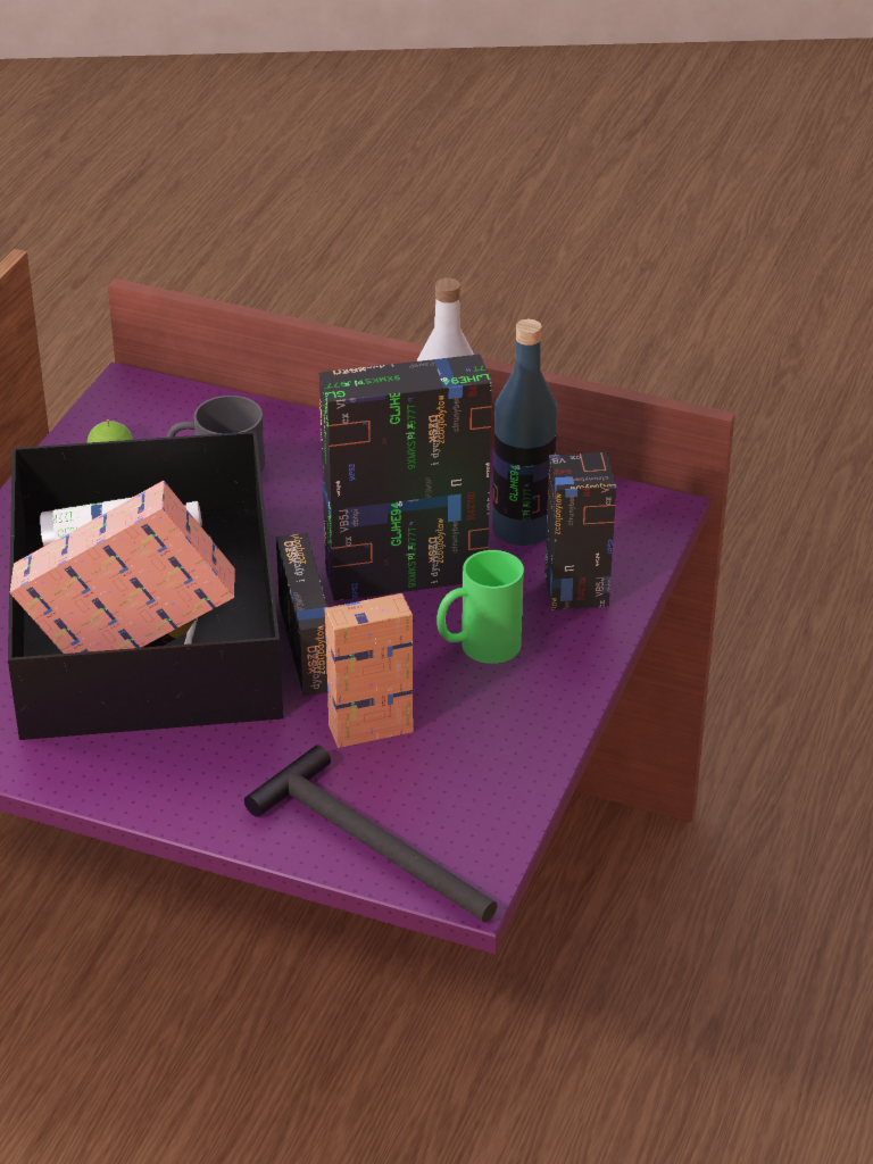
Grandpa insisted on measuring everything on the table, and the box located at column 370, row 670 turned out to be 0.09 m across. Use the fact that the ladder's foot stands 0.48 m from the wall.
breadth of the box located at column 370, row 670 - 0.09 m
